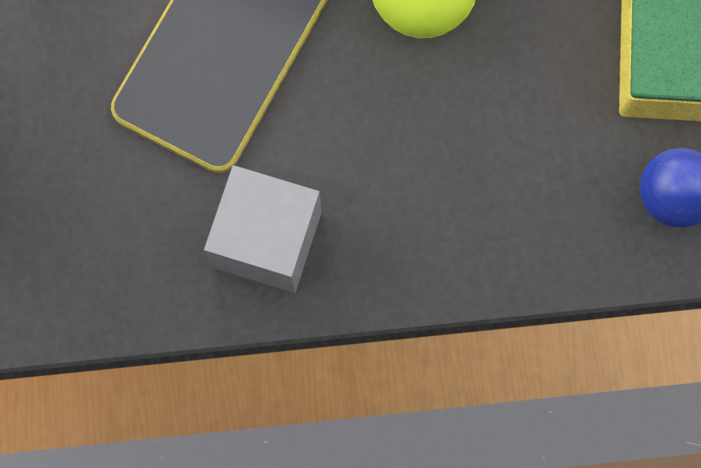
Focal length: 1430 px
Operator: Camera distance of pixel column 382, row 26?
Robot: 81 cm
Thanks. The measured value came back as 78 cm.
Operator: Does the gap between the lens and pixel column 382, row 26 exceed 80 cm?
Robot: no
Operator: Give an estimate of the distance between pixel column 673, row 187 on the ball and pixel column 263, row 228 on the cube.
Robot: 21 cm
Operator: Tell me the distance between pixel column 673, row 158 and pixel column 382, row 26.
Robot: 17 cm
